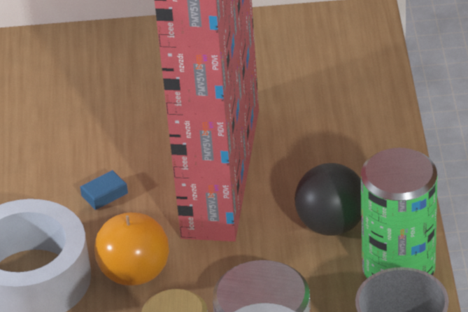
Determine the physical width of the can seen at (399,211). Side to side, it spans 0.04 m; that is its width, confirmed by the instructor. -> Measured across, the can seen at (399,211) comes to 0.04 m.
